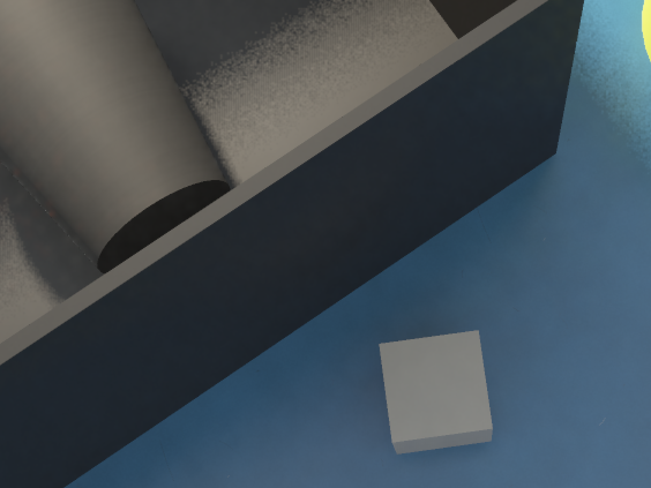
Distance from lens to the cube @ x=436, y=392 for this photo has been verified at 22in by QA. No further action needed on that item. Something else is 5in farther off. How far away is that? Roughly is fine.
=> 27in.
